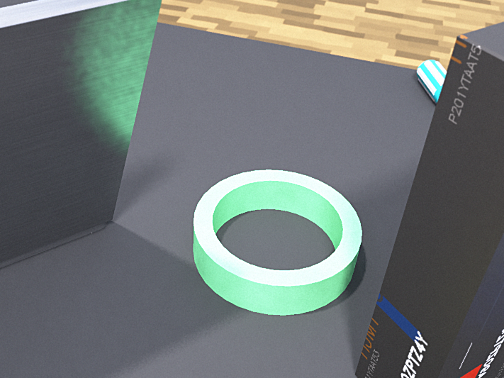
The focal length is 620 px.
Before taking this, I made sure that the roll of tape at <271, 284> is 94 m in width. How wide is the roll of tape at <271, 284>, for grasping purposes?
Roughly 94mm. The 94 m figure must have the wrong number or unit.
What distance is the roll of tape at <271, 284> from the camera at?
326mm
